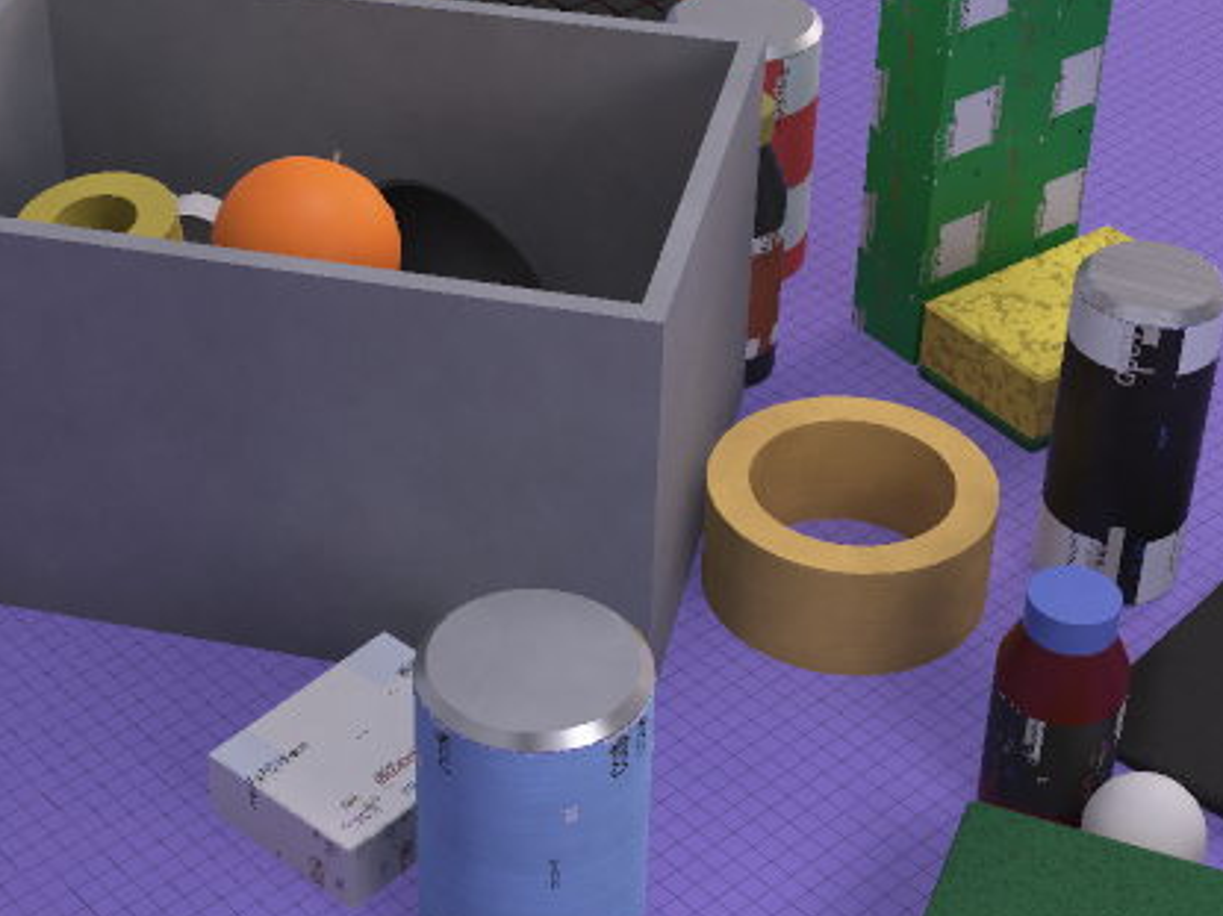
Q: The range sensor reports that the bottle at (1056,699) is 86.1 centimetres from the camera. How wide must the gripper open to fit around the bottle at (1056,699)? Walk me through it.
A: Distance = 86.1 cm, as given
Edge pixels: (995, 681), (1125, 706)
Span in pixels = √((1125 − 995)² + (706 − 681)²) = 132 px
Focal length ≈ 2650 px
Physical span = distance × span in pixels / focal length = 86.1 × 132 / 2650 = 4.3 cm
